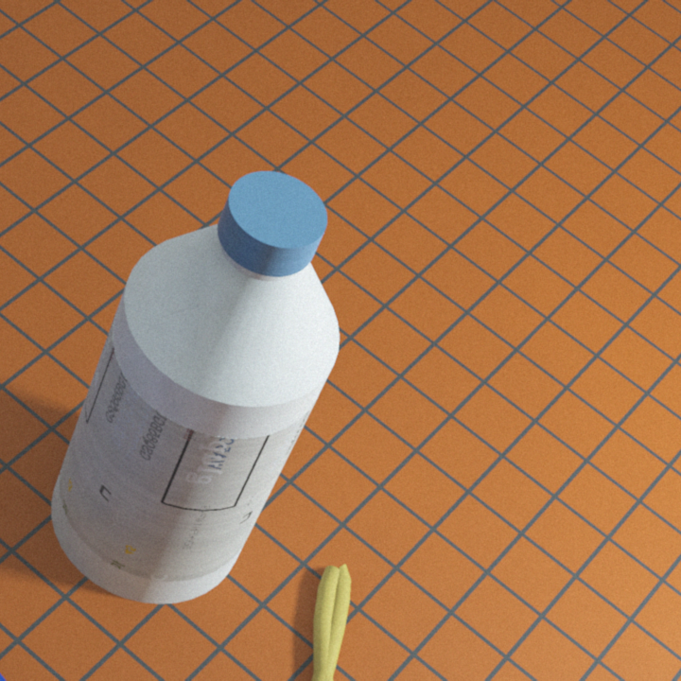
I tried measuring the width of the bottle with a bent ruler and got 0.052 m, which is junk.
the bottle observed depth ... 0.602 m
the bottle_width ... 0.067 m
